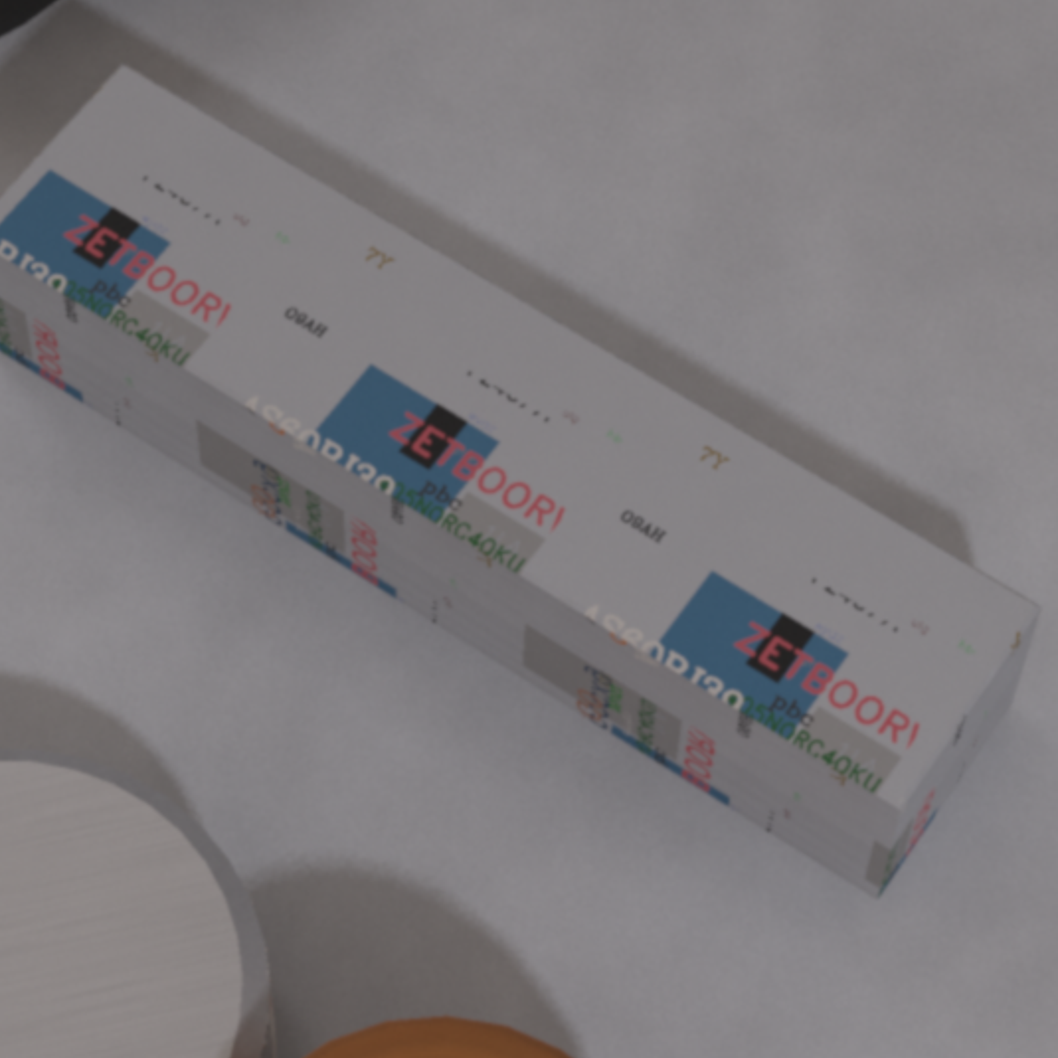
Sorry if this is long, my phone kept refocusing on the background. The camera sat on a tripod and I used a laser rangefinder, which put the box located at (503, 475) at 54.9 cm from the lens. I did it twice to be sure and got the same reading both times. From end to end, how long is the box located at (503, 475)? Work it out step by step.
Depth = 54.9 cm (your figure)
Endpoints: (24, 169), (970, 760)
Span in the image = √((970 − 24)² + (760 − 169)²) = 1115 px
Focal length ≈ 3700 px
True span = depth × span in the image ÷ focal length = 54.9 × 1115 ÷ 3700 = 16.5 cm
